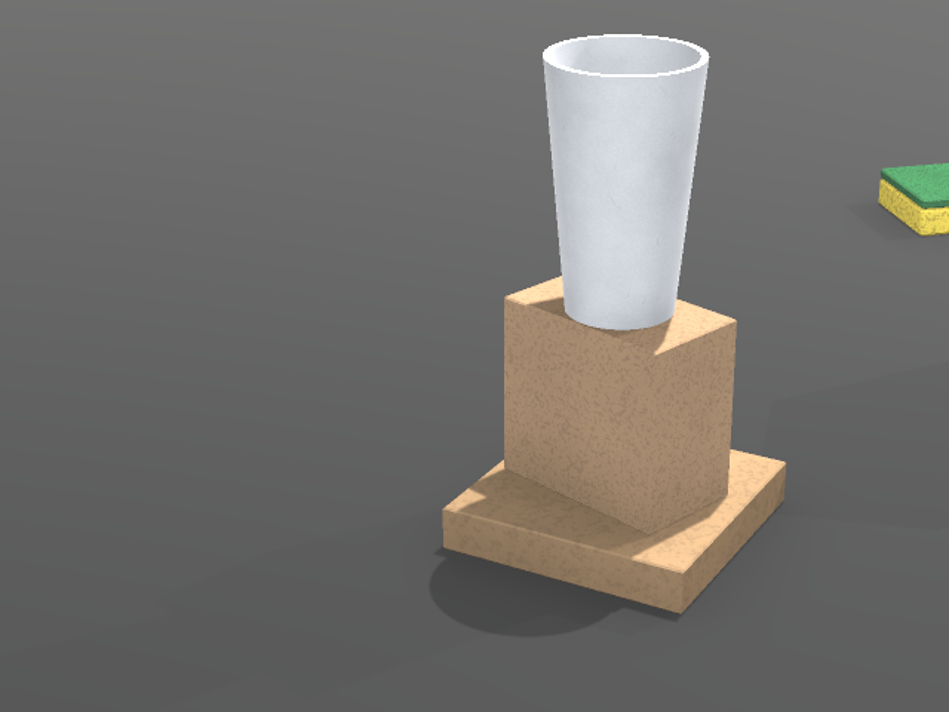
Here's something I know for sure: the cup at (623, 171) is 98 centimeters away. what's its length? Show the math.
Depth ~ 98.0 cm (from the question)
Opposite edges: (625, 34), (625, 328)
Size in the image = 328 - 34 = 294 px
Focal length ~ 1910 px
Real size = depth * size in the image / focal length = 98.0 * 294 / 1910 = 15.1 cm
